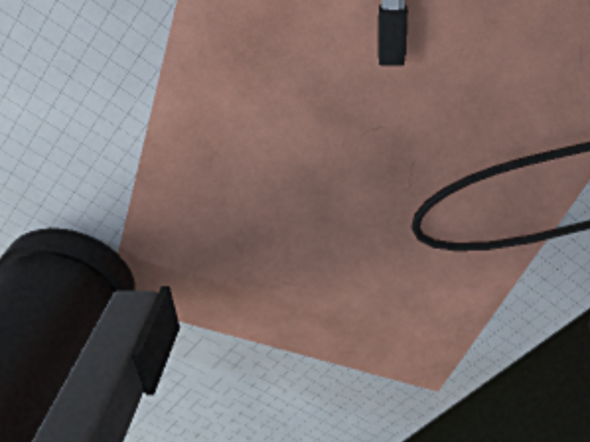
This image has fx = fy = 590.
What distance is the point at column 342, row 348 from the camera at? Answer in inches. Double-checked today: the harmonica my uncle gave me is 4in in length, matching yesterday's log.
I'd estimate 18.5in.
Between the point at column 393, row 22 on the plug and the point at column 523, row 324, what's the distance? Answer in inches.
My estimate is 10.2in.
